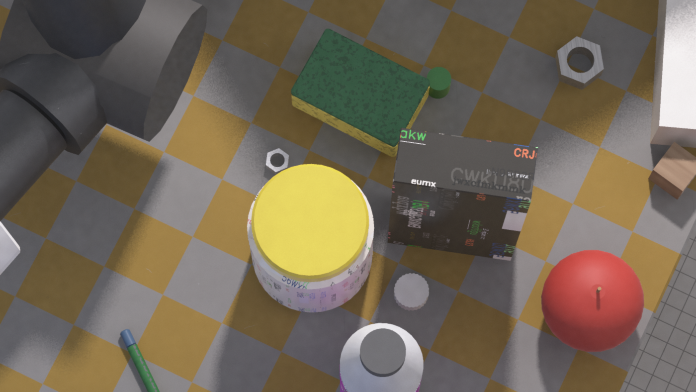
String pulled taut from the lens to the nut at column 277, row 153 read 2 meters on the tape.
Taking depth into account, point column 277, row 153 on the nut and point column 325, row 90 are 0.08 meters apart.
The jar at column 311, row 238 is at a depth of 1.85 meters.
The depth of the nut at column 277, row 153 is 2 meters.
